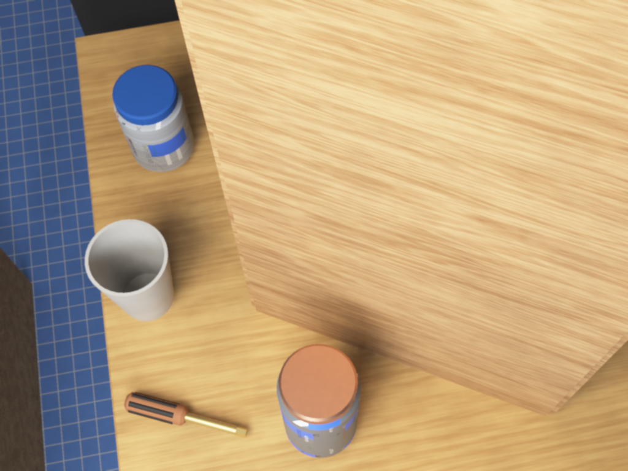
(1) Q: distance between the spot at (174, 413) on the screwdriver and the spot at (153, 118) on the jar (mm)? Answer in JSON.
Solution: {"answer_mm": 273}
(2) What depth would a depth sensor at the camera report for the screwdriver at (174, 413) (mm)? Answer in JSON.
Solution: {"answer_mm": 832}
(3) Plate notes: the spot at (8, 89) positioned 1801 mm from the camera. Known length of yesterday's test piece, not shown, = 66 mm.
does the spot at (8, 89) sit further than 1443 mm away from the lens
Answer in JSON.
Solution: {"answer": true}
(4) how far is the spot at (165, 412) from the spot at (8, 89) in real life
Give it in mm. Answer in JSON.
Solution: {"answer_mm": 1164}
